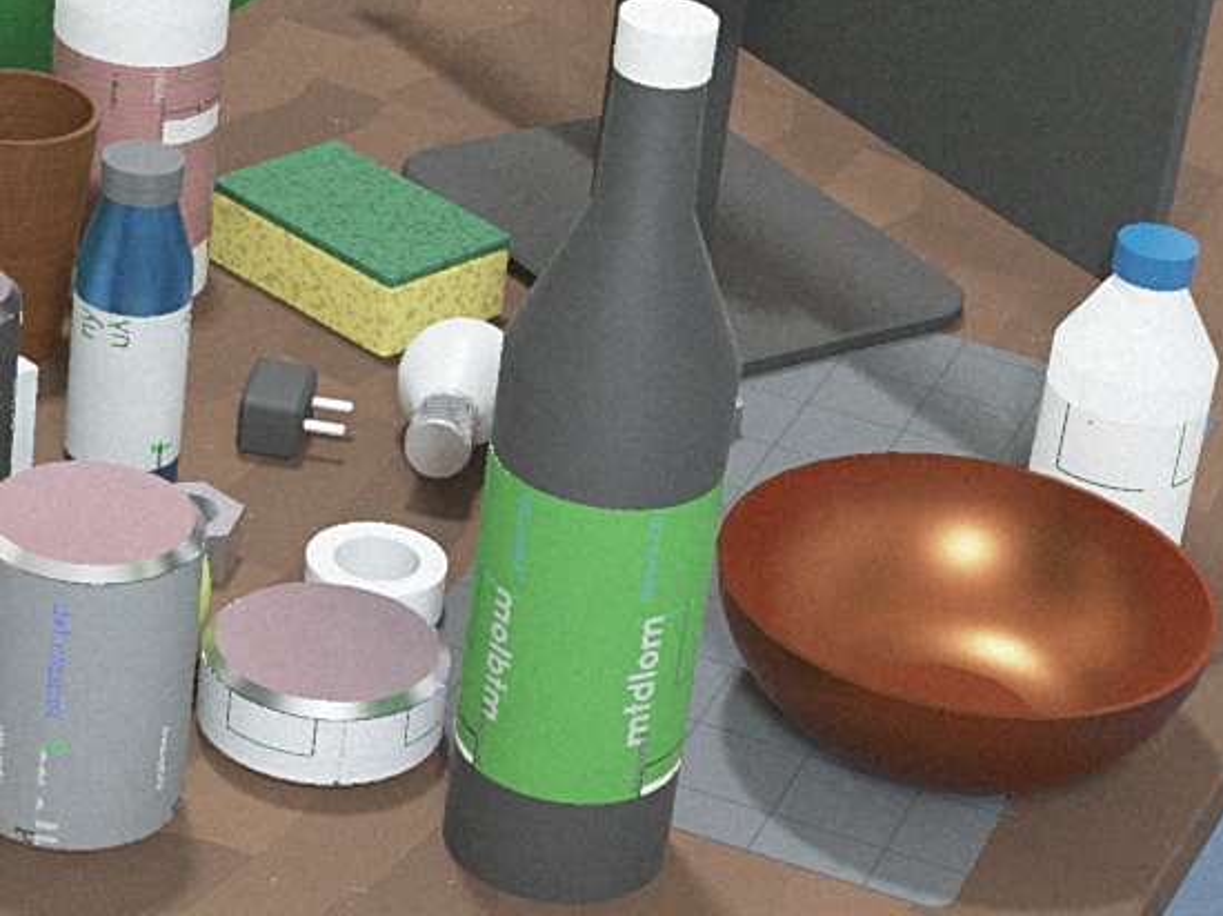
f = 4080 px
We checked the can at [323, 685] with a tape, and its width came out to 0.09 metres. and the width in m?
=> In reality, the can at [323, 685] is 0.09 metres wide.
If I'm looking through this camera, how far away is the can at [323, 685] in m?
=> The distance from the camera to the can at [323, 685] is 1.48 metres.
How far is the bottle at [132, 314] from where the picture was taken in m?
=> The z-distance from the camera to the bottle at [132, 314] is 1.61 metres.
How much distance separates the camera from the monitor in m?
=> The distance from the camera to the monitor is 1.75 metres.
